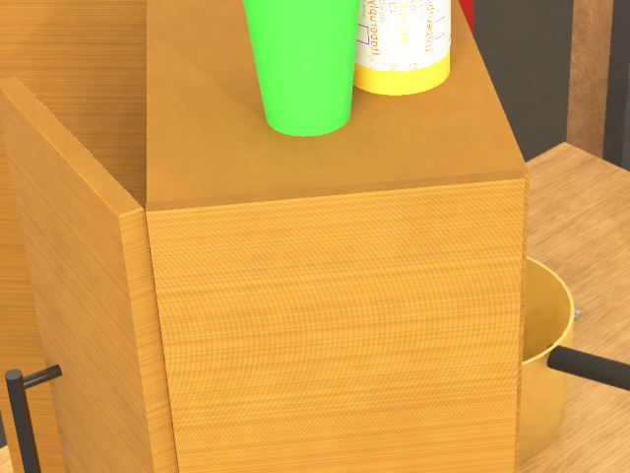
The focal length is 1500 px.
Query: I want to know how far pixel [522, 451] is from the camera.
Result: 1364 millimeters.
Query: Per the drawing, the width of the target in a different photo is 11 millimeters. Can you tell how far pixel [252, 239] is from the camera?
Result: 764 millimeters.
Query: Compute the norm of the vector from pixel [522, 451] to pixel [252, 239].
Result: 668 millimeters.
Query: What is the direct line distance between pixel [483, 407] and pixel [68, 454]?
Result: 322 millimeters.
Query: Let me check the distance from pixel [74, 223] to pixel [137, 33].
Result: 302 millimeters.
